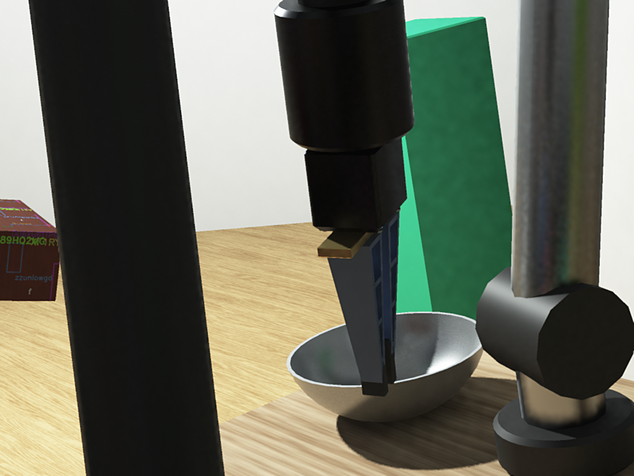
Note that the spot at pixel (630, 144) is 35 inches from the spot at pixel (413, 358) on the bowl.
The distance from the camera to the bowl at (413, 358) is 46.9 inches.
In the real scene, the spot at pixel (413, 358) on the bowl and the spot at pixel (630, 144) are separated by 35 inches, point to point.
